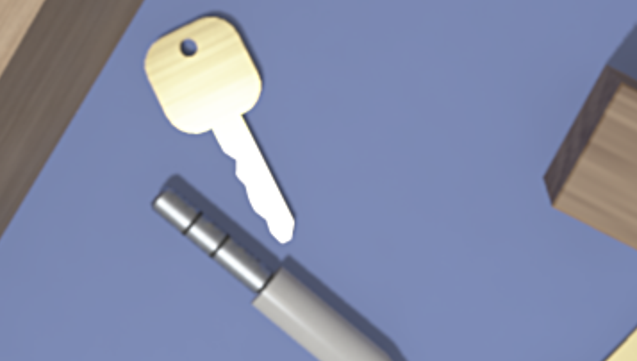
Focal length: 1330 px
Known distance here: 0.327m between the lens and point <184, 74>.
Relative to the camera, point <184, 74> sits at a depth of 0.327m.
